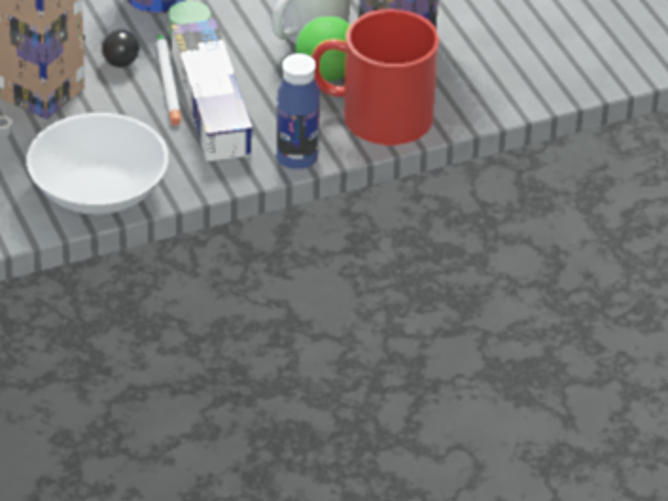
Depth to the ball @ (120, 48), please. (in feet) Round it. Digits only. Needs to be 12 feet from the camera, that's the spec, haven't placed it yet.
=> 10
